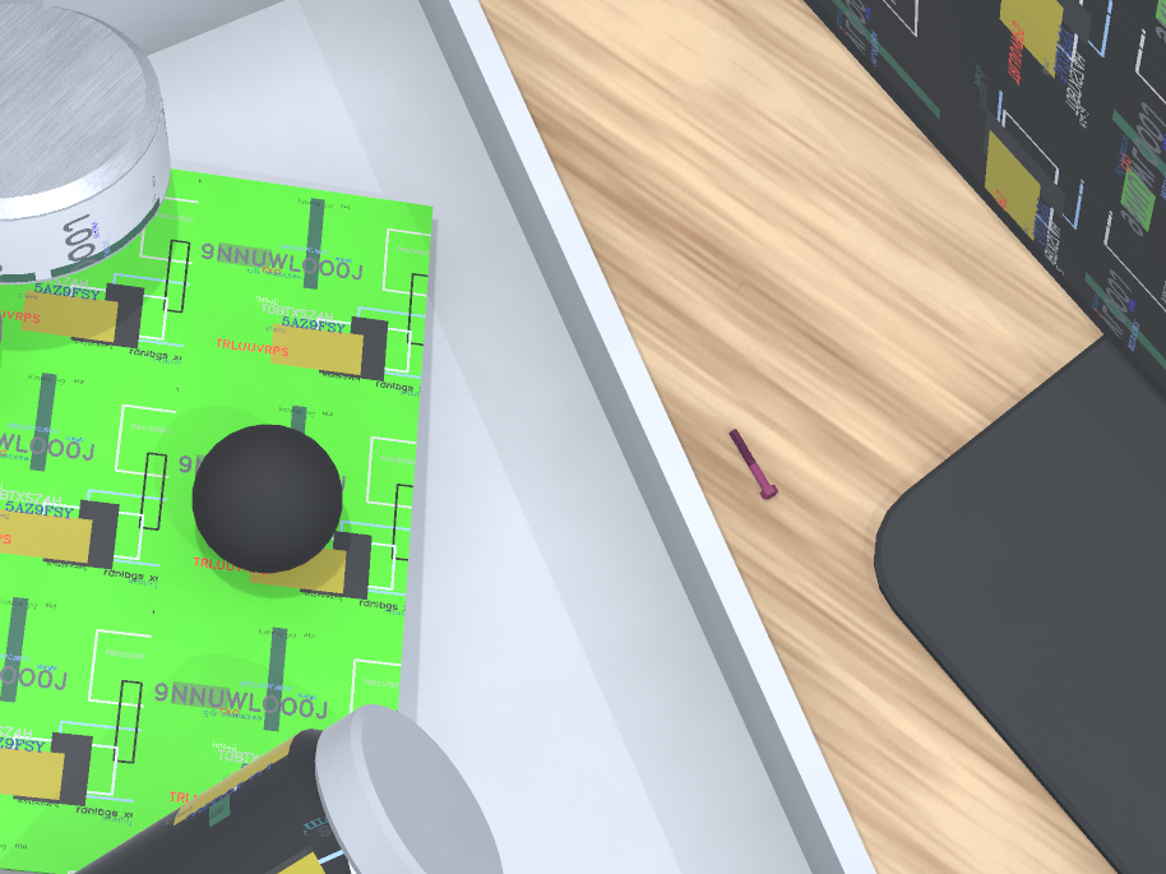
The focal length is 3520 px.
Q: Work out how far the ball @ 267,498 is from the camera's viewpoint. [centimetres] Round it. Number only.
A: 99
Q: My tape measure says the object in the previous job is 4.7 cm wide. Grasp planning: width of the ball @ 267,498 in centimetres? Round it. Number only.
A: 4
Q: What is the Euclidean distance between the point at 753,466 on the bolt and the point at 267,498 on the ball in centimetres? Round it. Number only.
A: 16
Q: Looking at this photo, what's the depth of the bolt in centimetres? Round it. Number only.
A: 108
